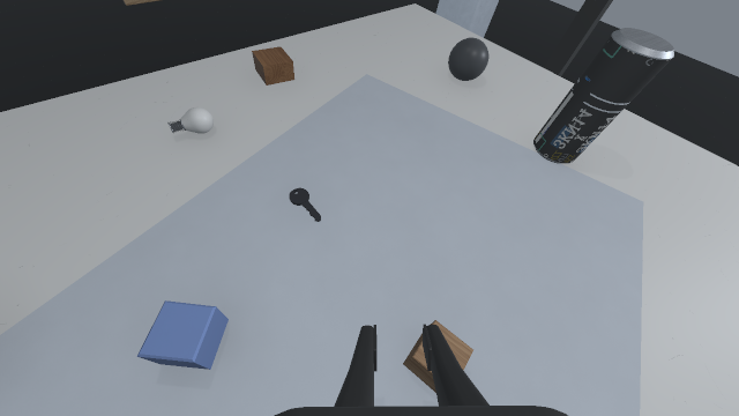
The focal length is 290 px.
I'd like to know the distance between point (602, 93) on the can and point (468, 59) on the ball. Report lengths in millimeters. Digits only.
179
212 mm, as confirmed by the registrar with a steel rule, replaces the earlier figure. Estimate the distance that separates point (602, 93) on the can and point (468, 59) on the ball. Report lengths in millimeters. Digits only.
212
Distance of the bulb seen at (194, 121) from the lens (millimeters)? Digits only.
345
